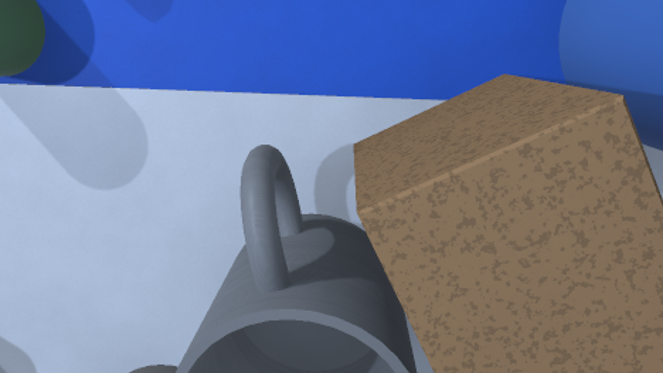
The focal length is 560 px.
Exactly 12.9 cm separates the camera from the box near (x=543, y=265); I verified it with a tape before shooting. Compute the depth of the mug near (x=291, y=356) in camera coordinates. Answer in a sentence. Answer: The camera is 23.7 cm from the mug near (x=291, y=356).
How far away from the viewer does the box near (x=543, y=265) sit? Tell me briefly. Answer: 12.9 cm, as you mentioned.
